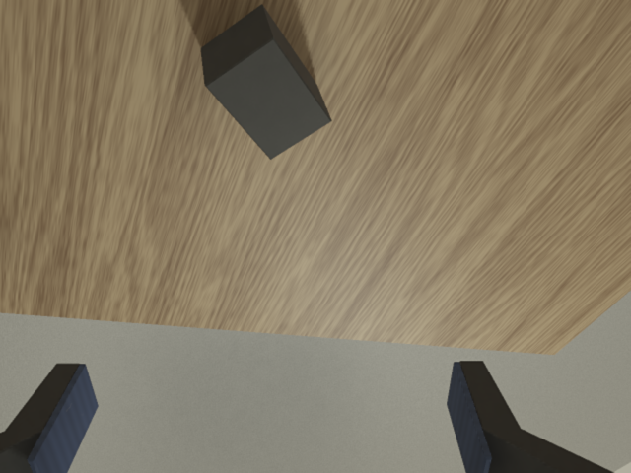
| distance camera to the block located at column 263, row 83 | 25 centimeters |
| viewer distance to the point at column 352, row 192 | 37 centimeters |
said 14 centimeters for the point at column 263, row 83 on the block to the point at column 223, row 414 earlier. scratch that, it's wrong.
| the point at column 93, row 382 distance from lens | 204 centimeters |
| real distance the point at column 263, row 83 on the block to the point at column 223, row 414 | 239 centimeters |
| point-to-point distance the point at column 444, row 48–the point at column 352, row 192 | 11 centimeters |
